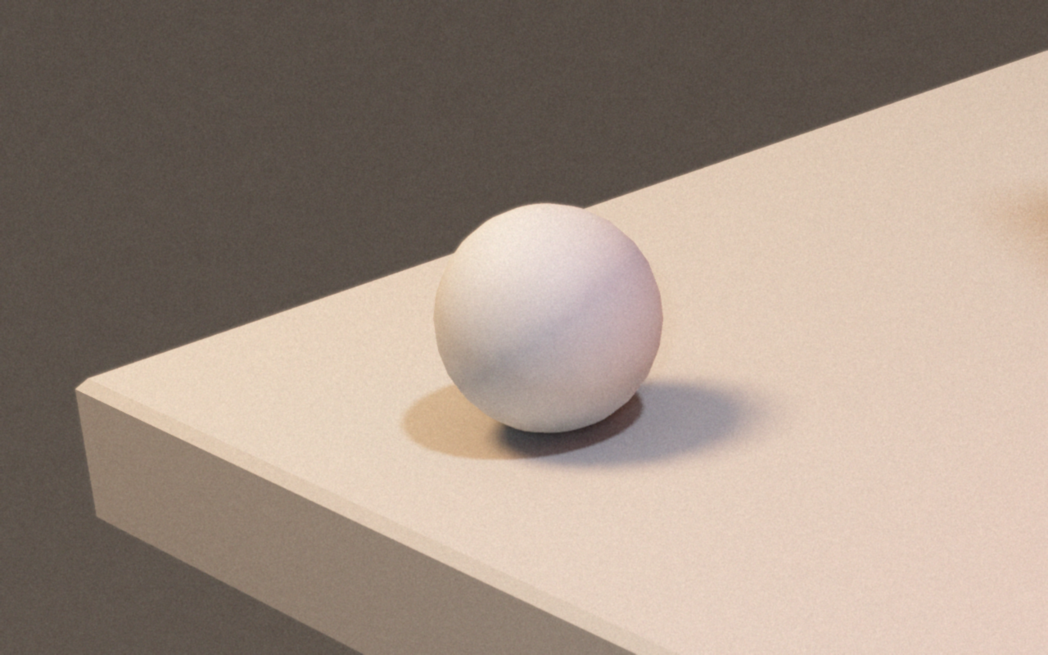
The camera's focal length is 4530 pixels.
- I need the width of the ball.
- about 3.9 centimetres
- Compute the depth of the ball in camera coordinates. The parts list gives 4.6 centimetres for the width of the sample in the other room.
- about 76.7 centimetres
